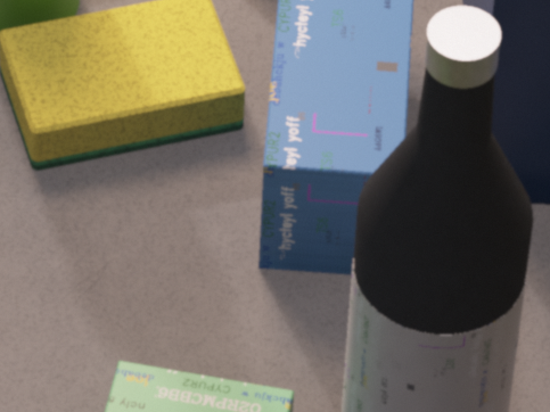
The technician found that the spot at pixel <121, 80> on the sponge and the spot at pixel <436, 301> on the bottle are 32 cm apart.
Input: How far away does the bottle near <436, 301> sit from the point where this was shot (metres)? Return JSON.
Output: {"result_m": 1.67}
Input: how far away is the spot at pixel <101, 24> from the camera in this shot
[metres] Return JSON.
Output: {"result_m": 1.96}
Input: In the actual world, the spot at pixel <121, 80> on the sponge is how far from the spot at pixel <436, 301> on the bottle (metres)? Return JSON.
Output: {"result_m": 0.32}
